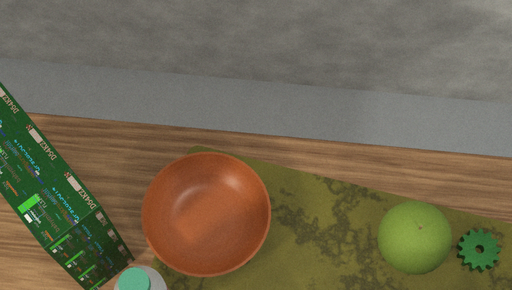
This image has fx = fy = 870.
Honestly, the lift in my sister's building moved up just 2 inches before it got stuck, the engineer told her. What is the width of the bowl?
6 inches
